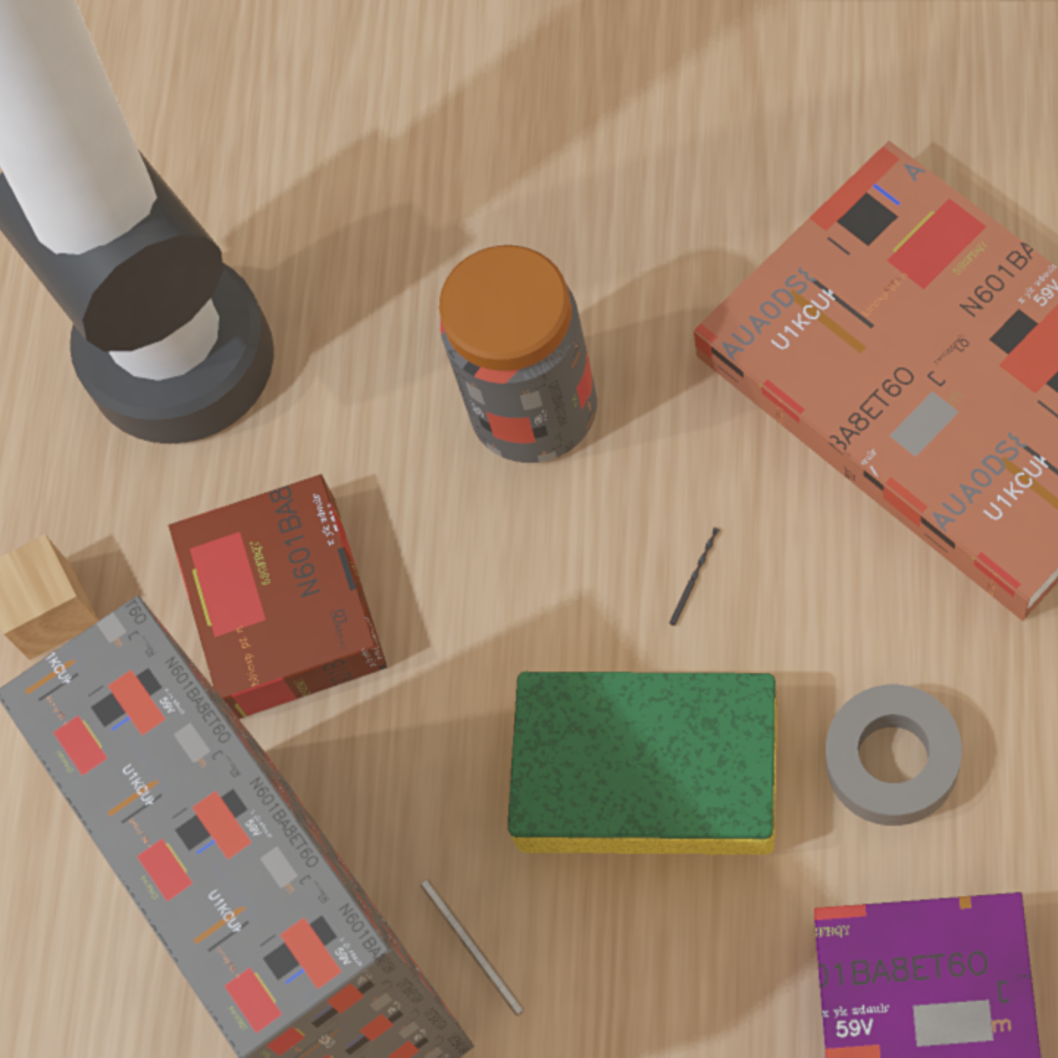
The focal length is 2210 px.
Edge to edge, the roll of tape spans 59 mm.
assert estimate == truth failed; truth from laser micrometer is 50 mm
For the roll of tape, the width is 50 mm.
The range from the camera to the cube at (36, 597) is 840 mm.
